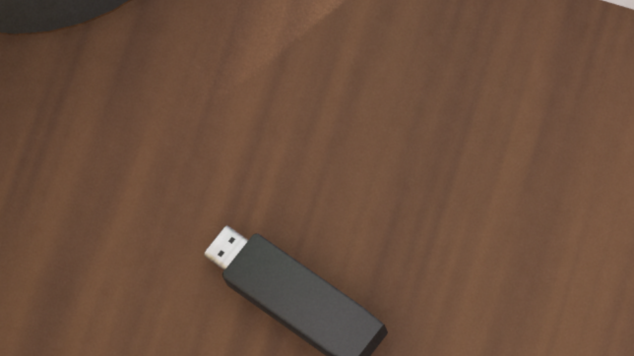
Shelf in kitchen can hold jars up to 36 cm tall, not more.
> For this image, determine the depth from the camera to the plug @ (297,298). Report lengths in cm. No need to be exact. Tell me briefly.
About 56 cm from the camera.
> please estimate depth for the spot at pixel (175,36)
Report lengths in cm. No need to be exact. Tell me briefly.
59 cm from the camera.
